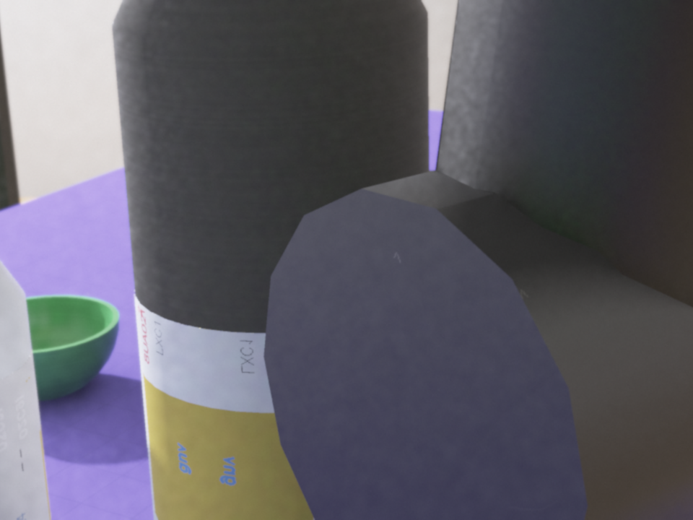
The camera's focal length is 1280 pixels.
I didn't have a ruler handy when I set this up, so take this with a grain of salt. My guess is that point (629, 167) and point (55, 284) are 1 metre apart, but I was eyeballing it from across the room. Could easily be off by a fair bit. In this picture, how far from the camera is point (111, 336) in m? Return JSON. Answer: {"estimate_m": 0.674}
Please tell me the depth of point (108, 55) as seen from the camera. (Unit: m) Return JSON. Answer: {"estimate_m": 3.424}
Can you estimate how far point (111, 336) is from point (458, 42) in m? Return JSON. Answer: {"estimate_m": 0.451}
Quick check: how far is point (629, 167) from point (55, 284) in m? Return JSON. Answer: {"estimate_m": 0.668}
